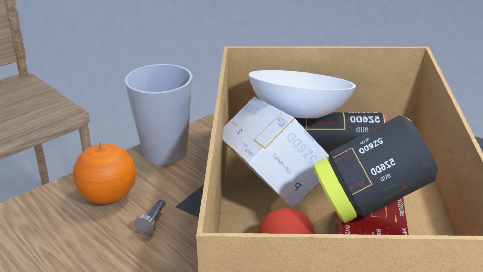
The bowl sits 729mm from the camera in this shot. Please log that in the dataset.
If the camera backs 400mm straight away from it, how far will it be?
1129mm
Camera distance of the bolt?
roughly 710mm
